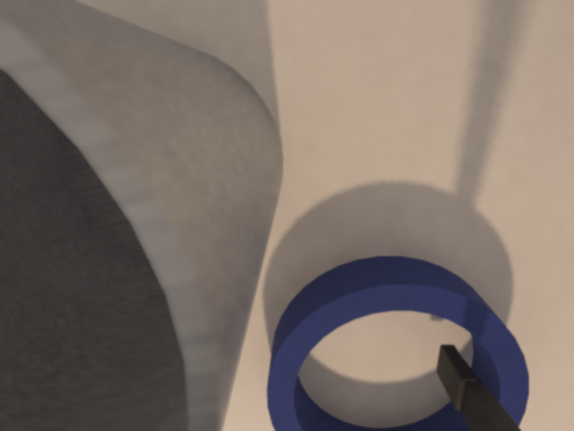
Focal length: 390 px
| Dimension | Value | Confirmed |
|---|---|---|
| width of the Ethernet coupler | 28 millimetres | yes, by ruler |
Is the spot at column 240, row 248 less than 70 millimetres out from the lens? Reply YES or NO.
YES
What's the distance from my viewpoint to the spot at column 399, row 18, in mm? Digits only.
128
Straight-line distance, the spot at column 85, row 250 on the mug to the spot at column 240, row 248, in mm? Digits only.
110
